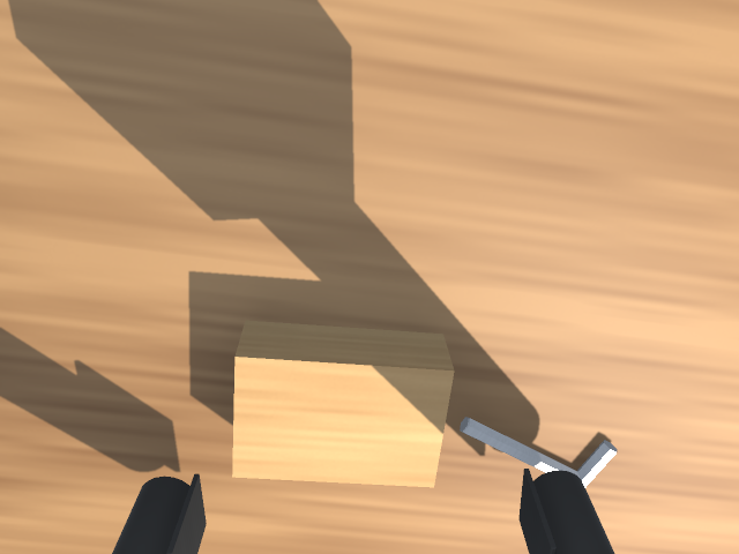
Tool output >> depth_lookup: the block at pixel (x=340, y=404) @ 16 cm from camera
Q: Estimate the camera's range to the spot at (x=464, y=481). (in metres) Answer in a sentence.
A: The distance between the lens and the spot at (x=464, y=481) is 0.195 m.
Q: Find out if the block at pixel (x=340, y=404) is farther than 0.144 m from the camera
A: Yes
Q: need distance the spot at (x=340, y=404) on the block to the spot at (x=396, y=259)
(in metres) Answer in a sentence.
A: From the spot at (x=340, y=404) on the block to the spot at (x=396, y=259) it is 0.039 m.
